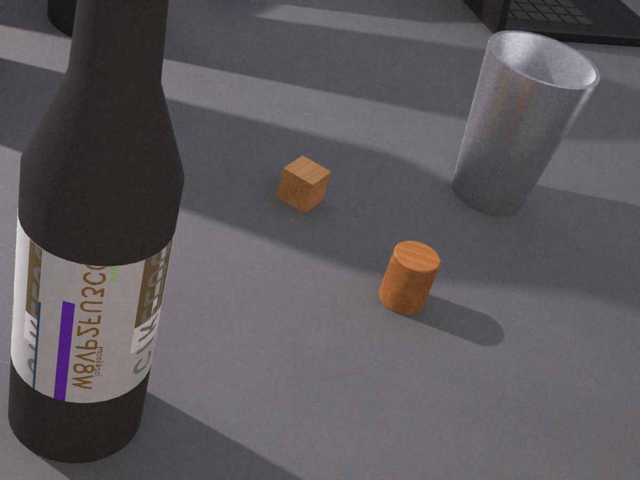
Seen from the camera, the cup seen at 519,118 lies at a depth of 59.1 cm.
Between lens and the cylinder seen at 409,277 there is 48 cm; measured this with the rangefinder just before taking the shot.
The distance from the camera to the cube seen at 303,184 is 53.7 cm.
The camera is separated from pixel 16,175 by 51 cm.
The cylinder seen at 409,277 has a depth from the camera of 48 cm.
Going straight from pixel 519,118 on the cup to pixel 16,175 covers 28.5 cm.
